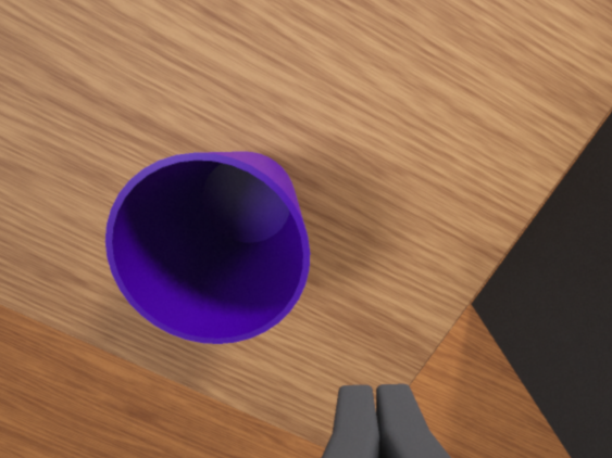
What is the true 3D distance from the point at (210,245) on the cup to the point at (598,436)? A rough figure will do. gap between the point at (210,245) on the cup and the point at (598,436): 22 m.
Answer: That 22 m doesn't fit this picture. I'd estimate 22 inches.
